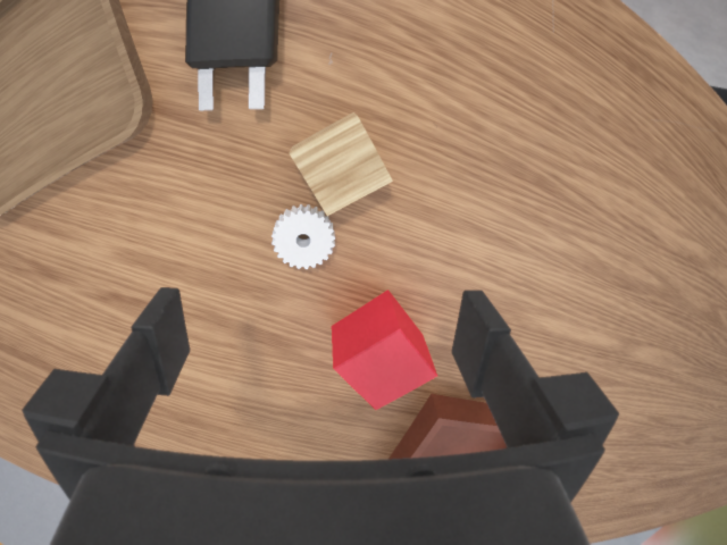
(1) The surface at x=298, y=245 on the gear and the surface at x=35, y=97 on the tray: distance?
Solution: Approx. 0.159 m
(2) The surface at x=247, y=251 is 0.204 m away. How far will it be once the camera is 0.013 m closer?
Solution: 0.191 m
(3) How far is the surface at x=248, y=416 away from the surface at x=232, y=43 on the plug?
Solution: Approx. 0.231 m
